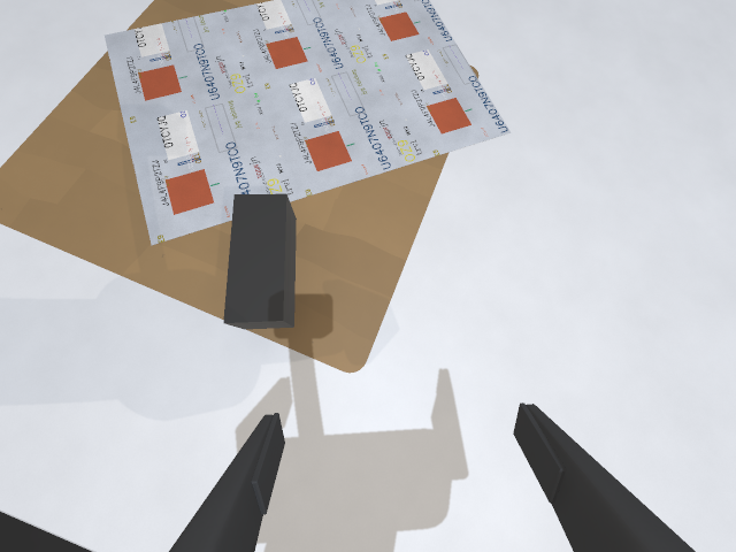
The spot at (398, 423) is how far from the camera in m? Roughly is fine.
0.19 metres
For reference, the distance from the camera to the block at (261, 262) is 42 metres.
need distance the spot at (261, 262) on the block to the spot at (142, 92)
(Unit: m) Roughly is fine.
0.2 metres
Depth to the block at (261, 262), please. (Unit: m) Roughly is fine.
42 metres can't be right. It looks like about 0.17 metres.
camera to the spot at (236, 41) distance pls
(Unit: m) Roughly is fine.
0.26 metres
